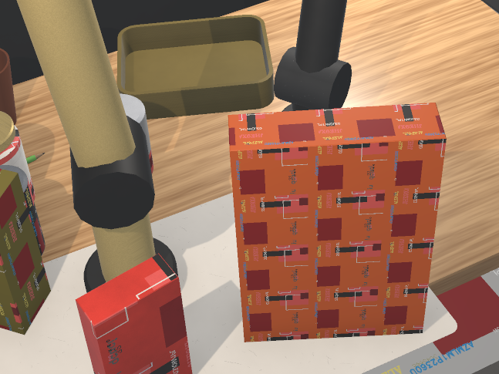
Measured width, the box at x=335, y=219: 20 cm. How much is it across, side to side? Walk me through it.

True size = 20.0 cm (given)
There's nothing to calculate: the width is 20.0 cm.
